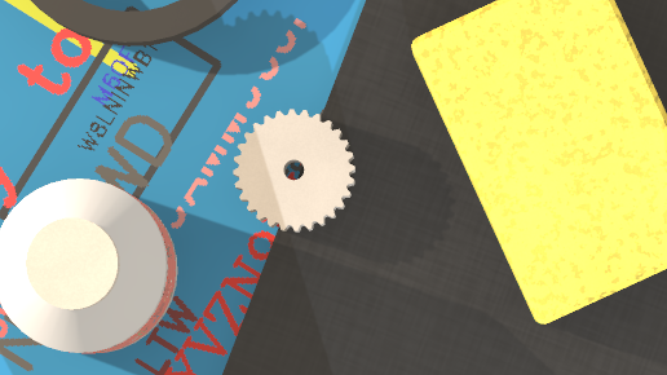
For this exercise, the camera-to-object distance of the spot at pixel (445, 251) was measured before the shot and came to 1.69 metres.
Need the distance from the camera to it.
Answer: That's 1.69 metres.
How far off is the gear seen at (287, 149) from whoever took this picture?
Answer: That's 1.67 metres.
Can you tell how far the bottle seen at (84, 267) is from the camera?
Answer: The camera is 1.59 metres from the bottle seen at (84, 267).
